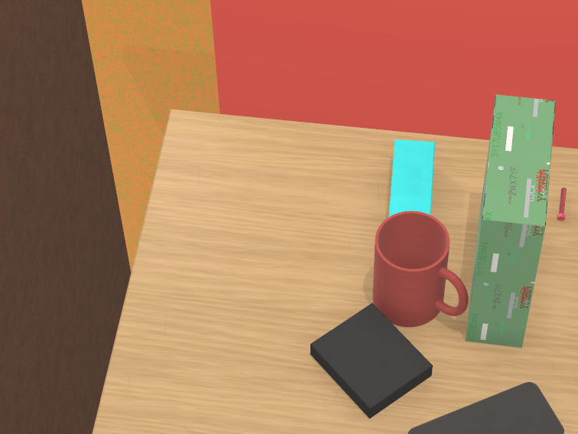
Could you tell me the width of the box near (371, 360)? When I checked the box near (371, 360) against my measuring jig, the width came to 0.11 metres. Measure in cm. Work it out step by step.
True span ≈ 11.0 cm (given)
No estimate is needed, so the answer is 11.0 cm.
